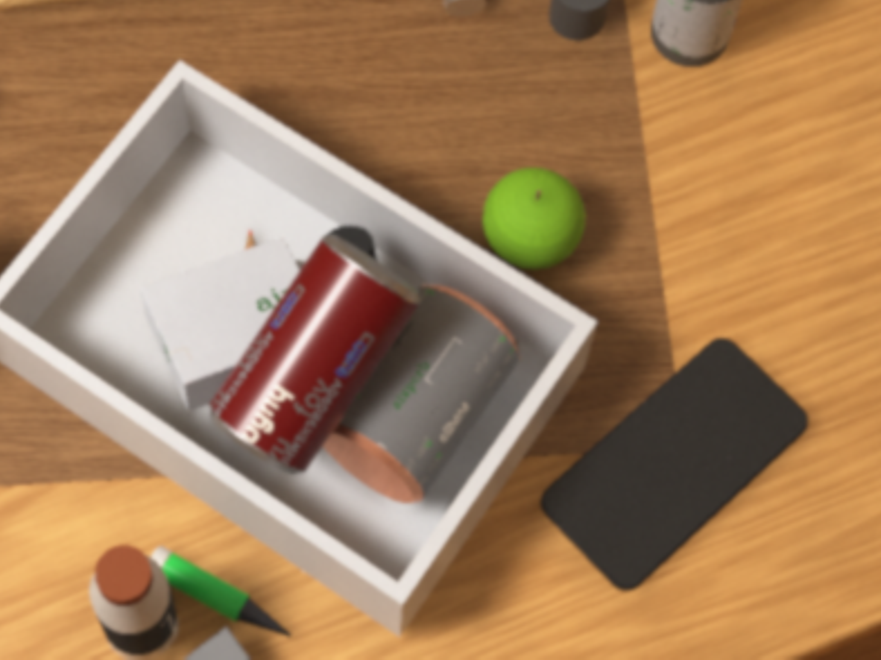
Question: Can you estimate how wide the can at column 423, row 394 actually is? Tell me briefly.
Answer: The span of the can at column 423, row 394 from edge to edge is 0.06 meters.

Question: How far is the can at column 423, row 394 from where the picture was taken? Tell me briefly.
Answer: The range from the camera to the can at column 423, row 394 is 1.24 meters.

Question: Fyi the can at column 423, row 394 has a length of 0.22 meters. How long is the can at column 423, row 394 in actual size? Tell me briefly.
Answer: The span of the can at column 423, row 394 along its longest direction is 0.22 meters.

